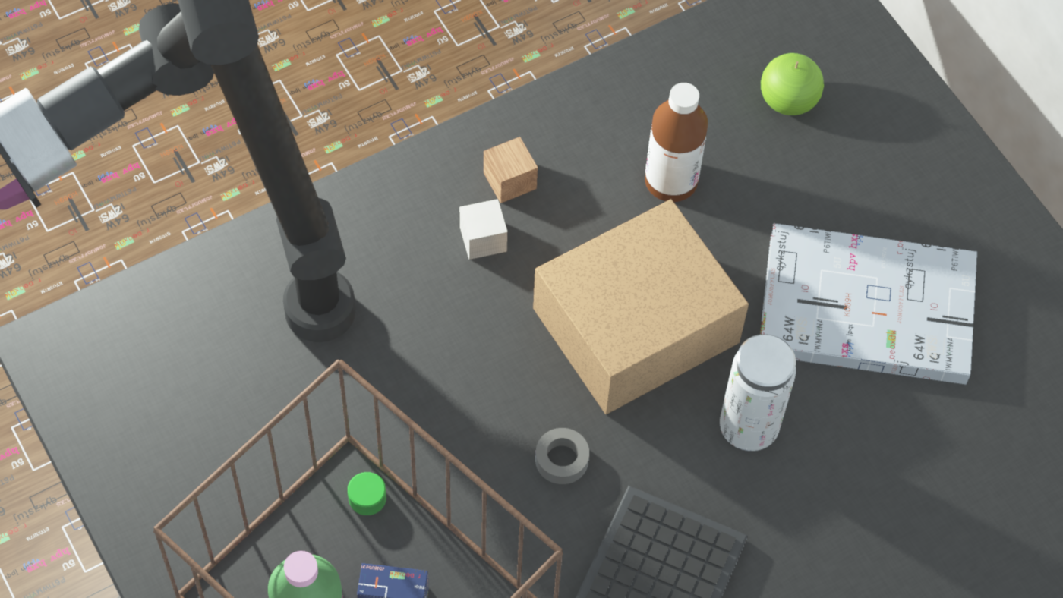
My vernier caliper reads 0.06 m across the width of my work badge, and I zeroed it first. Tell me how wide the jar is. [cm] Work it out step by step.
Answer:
Depth ≈ 209.7 cm
Opposite edges: (728, 385), (788, 400)
Apparent span = sqrt((788 - 728)^2 + (400 - 385)^2) = 62 px
Focal length ≈ 2130 px
True span = depth * apparent span / focal length = 209.7 * 62 / 2130 = 6.1 cm
